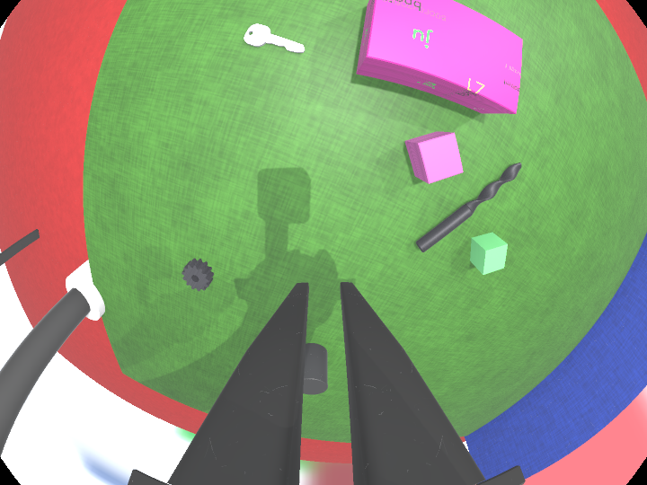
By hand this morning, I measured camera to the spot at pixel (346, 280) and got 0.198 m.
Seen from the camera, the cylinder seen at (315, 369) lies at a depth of 0.204 m.
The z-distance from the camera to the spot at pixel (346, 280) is 0.198 m.
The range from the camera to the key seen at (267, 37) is 0.114 m.
